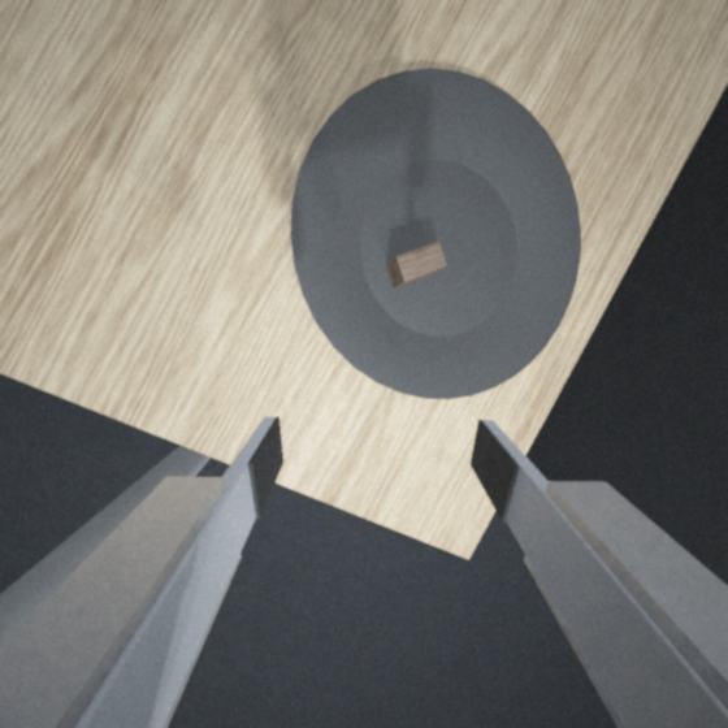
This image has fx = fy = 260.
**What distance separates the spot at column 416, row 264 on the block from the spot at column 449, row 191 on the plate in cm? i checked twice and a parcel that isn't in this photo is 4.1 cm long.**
8.7 cm

